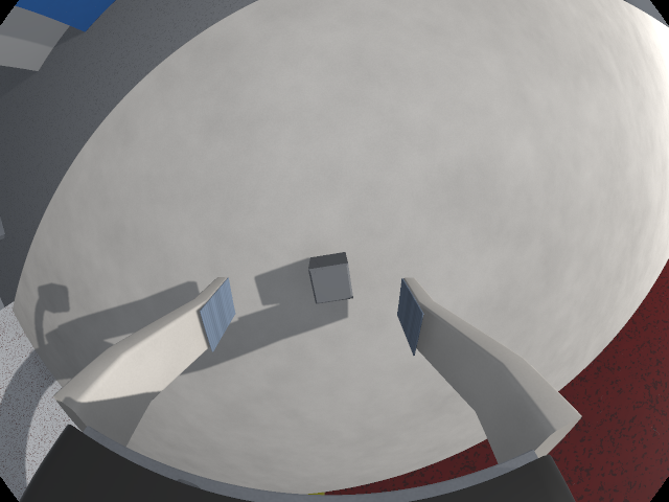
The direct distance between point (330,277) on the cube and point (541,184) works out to 16.4 cm.
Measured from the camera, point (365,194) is 13.4 cm away.
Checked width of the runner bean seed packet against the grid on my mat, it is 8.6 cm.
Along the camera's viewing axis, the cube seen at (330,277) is 12.6 cm out.
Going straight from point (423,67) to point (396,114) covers 3.7 cm.
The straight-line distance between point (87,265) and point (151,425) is 22.5 cm.
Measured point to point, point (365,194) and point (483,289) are 10.9 cm apart.
